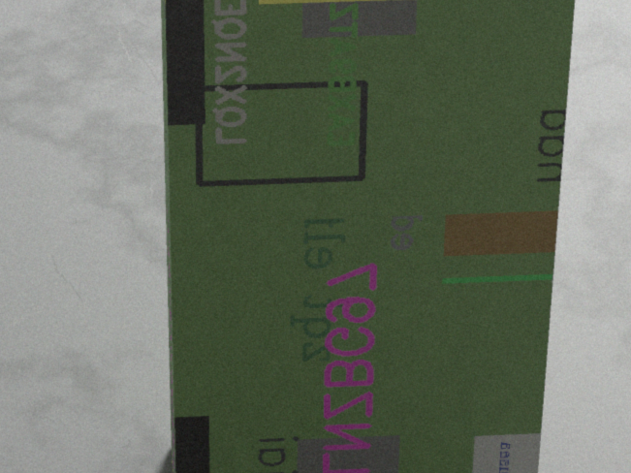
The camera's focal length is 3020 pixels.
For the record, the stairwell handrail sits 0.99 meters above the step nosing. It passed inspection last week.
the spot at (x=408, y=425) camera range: 0.68 meters
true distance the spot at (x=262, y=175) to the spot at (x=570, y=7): 0.07 meters
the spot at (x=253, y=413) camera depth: 0.67 meters
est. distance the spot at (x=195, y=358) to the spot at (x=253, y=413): 0.02 meters
